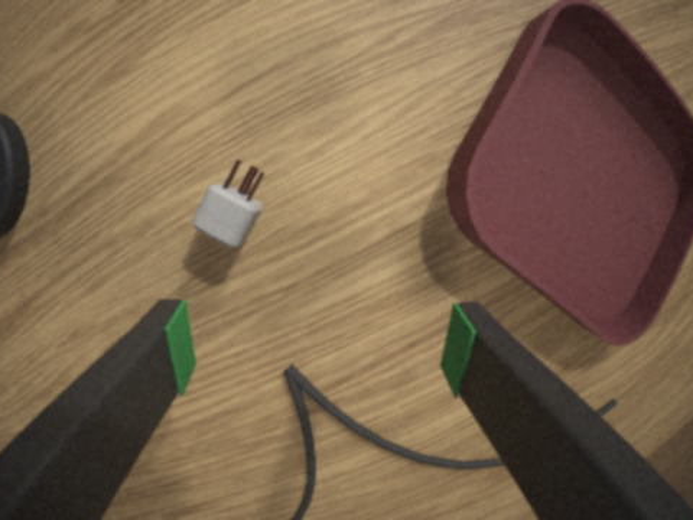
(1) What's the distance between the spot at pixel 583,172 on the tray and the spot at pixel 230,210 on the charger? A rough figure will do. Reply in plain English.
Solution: About 20 centimeters apart.
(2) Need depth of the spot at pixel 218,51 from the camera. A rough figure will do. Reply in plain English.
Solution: Its depth is about 18 centimeters.
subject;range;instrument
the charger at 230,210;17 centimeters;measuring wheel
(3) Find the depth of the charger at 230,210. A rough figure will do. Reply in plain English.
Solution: You said it's 17 centimeters.
